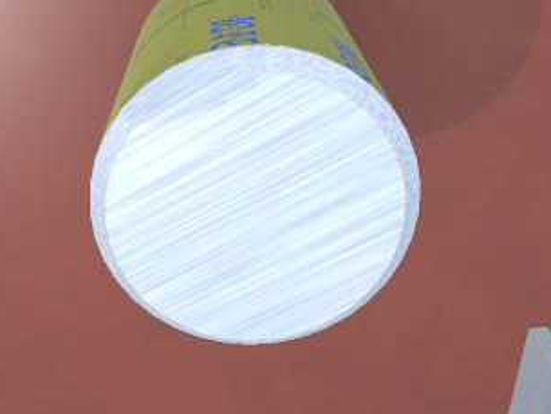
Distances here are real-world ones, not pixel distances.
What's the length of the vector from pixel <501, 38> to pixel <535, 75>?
1.9 centimeters
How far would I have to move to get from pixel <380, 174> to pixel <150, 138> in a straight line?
4.9 centimeters
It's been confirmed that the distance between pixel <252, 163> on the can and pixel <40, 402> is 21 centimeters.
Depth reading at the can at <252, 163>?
16.1 centimeters
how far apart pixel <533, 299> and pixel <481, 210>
4.8 centimeters
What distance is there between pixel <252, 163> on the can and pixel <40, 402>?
21 centimeters
